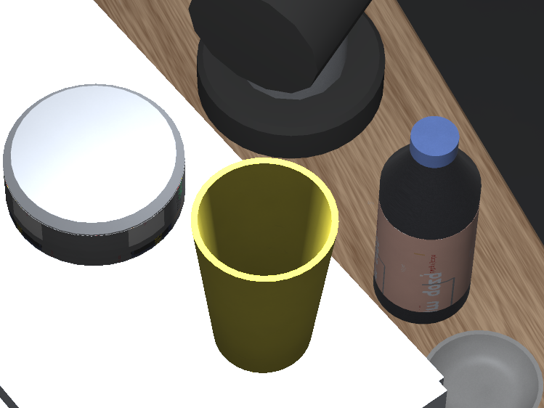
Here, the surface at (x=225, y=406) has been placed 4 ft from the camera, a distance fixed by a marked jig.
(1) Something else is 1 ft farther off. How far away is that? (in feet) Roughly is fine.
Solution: 5 ft
